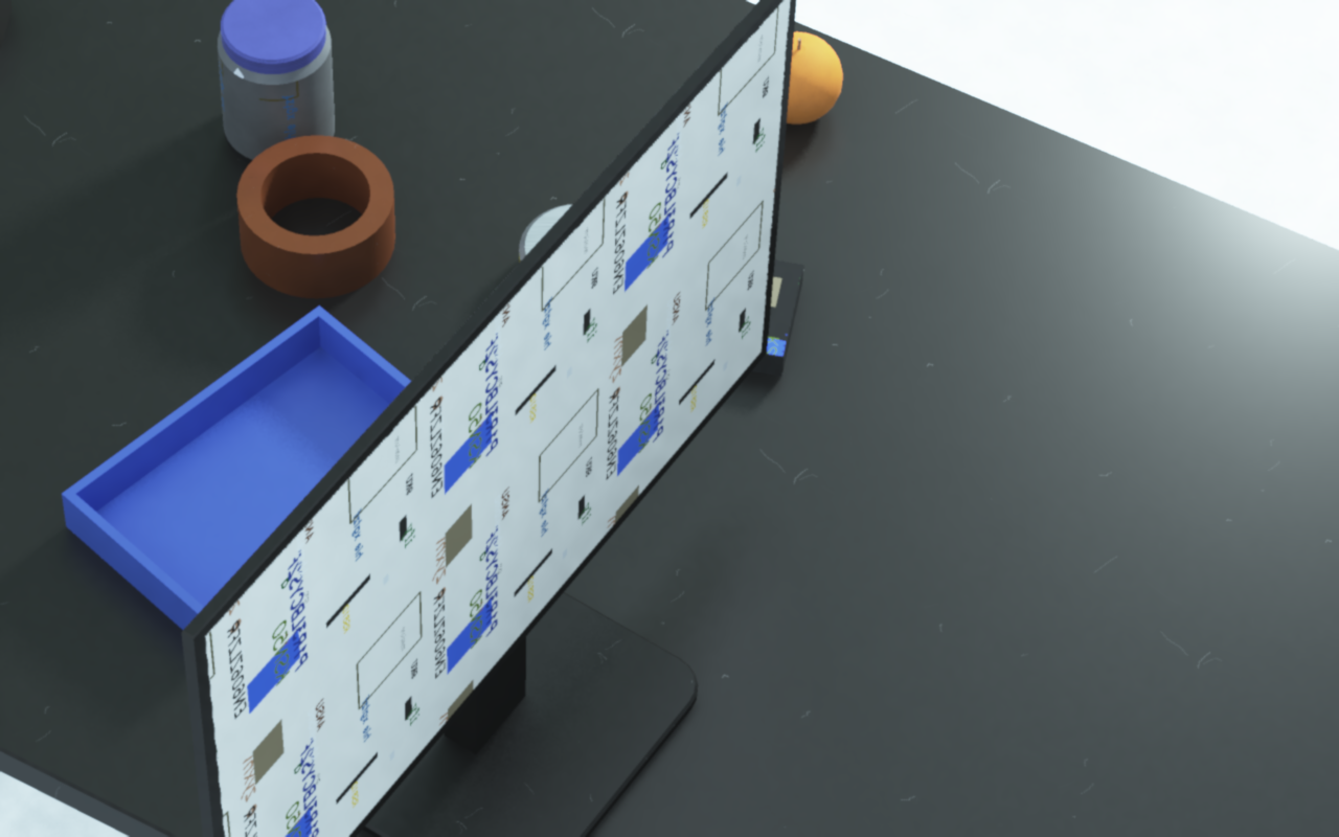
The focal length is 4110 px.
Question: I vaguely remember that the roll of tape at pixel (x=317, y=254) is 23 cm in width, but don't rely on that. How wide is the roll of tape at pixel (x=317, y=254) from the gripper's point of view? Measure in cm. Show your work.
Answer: Distance ≈ 283.8 cm
Endpoints: (239, 219), (394, 214)
Size in pixels = √((394 − 239)² + (219 − 214)²) = 155 px
Physical size = distance × size in pixels / focal length = 283.8 × 155 / 4110 = 10.7 cm
